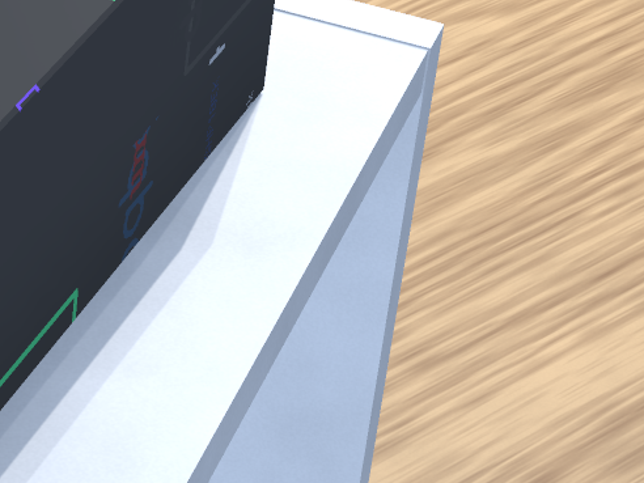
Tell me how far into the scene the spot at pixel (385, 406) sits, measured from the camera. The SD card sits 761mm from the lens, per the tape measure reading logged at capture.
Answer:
864mm
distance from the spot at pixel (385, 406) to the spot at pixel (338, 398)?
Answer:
138mm
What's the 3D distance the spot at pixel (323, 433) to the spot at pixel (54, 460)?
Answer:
204mm
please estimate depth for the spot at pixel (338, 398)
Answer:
727mm
